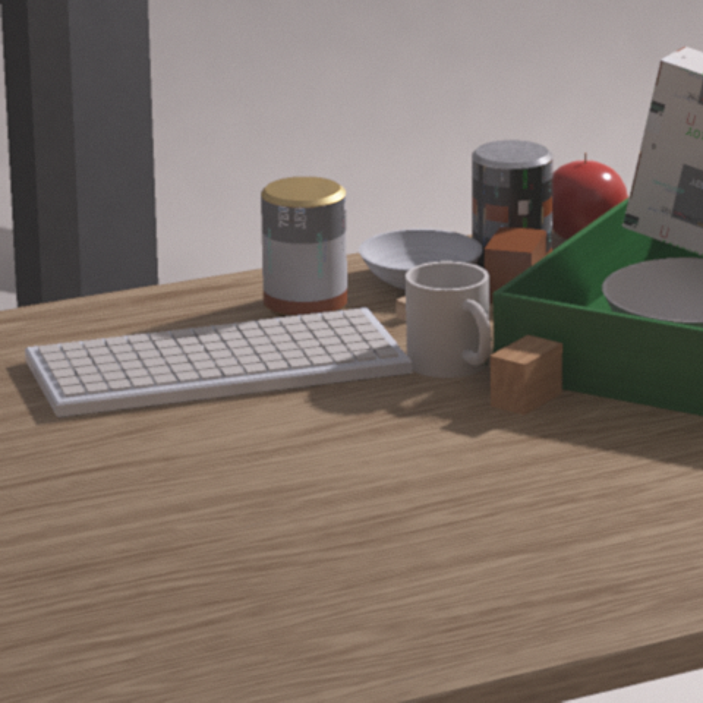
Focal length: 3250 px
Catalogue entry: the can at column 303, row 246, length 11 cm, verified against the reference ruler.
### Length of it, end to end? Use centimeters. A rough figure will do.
11 cm.

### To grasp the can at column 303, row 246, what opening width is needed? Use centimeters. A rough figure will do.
7 cm.

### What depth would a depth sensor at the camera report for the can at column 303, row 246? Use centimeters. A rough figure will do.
256 cm.

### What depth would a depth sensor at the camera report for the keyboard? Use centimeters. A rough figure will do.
246 cm.

